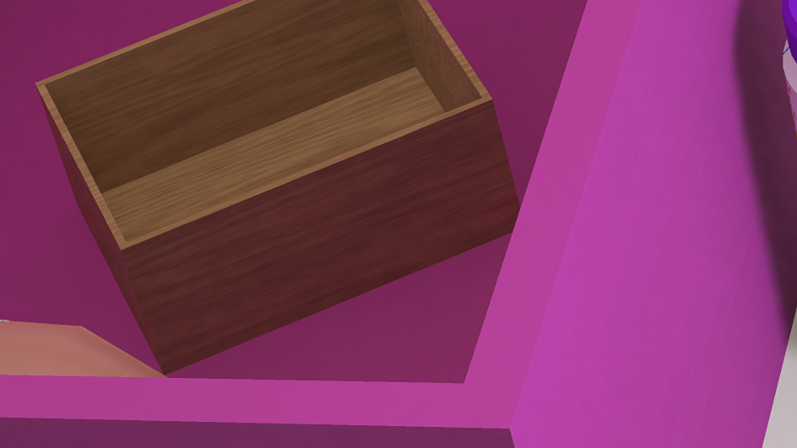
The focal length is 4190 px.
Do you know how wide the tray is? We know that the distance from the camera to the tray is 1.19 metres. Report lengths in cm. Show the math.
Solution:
Distance = 119.0 cm, as given
Edge pixels: (91, 232), (475, 74)
Size in pixels = √((475 - 91)² + (232 - 74)²) = 415 px
Physical size = distance × size in pixels / focal length = 119.0 × 415 / 4190 = 11.8 cm
